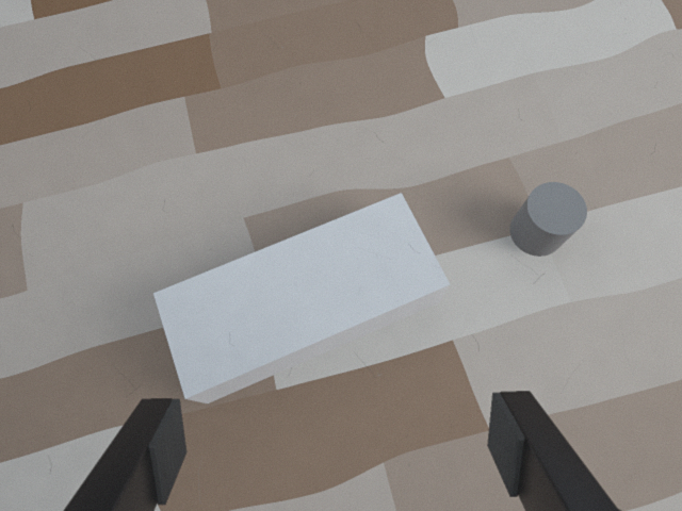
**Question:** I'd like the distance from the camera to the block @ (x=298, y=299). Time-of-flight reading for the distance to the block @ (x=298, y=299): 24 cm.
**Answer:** 24 cm

